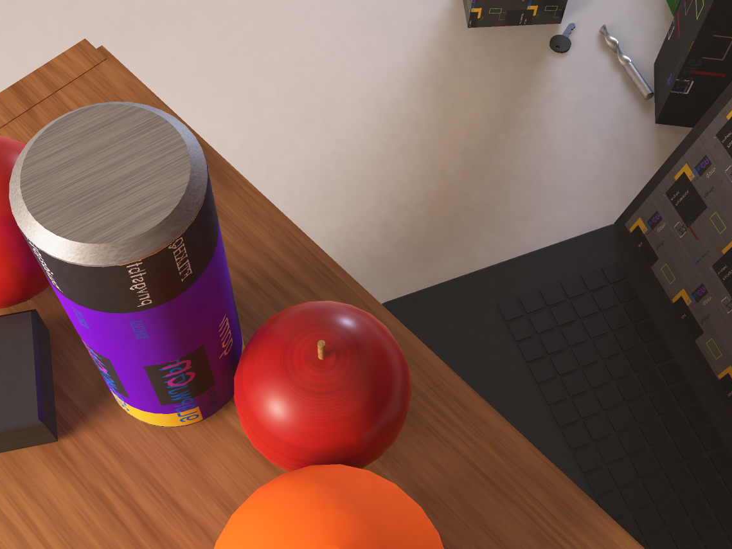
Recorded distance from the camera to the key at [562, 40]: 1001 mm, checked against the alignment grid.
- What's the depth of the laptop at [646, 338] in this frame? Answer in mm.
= 831
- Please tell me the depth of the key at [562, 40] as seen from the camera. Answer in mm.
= 1001
